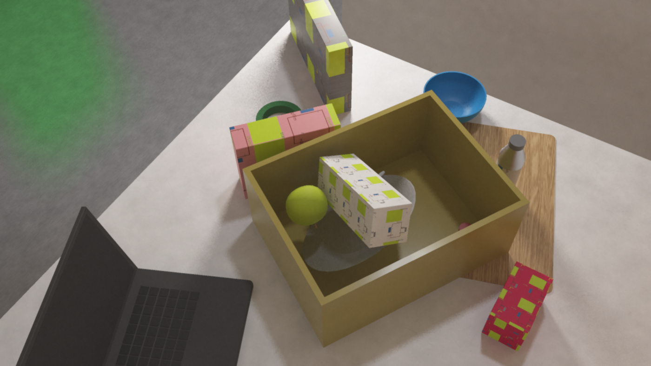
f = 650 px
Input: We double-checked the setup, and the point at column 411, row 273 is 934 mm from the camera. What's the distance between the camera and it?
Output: 934 mm
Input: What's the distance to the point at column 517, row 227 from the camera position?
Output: 1005 mm
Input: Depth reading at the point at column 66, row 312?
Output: 872 mm
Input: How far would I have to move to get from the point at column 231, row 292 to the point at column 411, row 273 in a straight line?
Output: 290 mm
